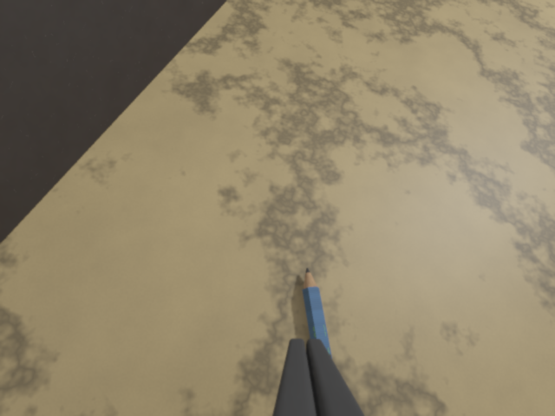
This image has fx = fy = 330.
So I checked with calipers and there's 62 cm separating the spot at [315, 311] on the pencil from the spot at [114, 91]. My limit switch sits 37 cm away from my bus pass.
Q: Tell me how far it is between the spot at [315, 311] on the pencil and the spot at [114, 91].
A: 62 cm.
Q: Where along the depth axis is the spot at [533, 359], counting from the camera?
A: About 14 cm.
